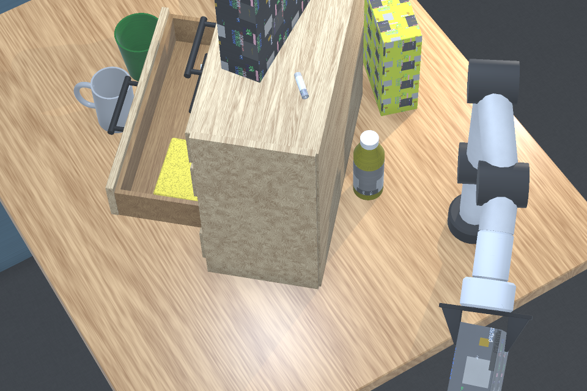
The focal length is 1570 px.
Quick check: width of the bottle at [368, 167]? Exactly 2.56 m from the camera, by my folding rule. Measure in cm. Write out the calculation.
Depth = 256.0 cm (your figure)
Edge pixels: (353, 164), (383, 165)
Size in pixels = √((383 - 353)² + (165 - 164)²) = 30 px
Physical size = depth × size in pixels / focal length = 256.0 × 30 / 1570 = 4.9 cm
